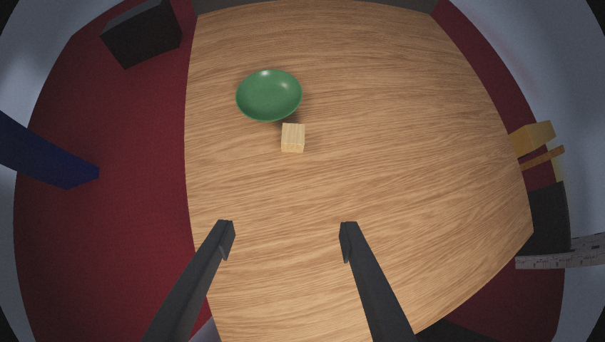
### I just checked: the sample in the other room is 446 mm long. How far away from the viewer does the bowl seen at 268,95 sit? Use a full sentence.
The depth of the bowl seen at 268,95 is 470 mm.

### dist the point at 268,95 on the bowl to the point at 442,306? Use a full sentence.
The Euclidean distance from the point at 268,95 on the bowl to the point at 442,306 measures 691 mm.

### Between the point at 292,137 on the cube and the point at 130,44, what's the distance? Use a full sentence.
A straight line from the point at 292,137 on the cube to the point at 130,44 would be 2159 mm long.

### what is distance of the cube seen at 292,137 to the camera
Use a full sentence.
The distance from the camera to the cube seen at 292,137 is 397 mm.

